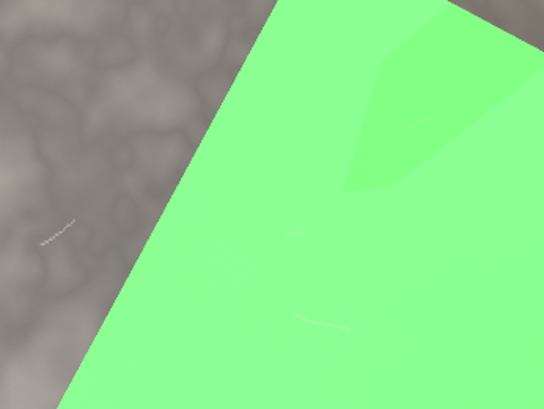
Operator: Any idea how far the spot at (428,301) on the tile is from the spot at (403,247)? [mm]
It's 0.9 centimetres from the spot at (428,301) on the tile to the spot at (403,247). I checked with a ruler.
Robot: 9 mm
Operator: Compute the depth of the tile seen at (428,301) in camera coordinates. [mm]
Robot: about 141 mm
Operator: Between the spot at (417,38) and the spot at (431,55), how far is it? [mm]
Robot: about 3 mm
